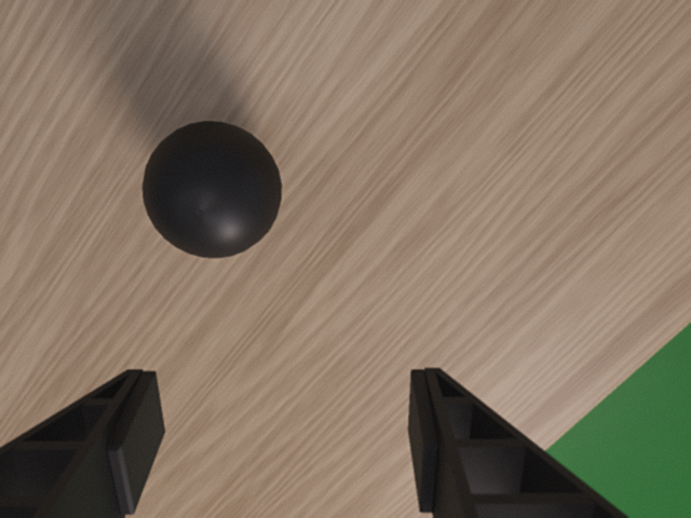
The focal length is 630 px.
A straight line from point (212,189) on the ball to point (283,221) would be 4.7cm long.
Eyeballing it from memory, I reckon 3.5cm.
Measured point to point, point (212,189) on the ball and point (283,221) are 4.7cm apart.
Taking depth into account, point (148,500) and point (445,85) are 19.8cm apart.
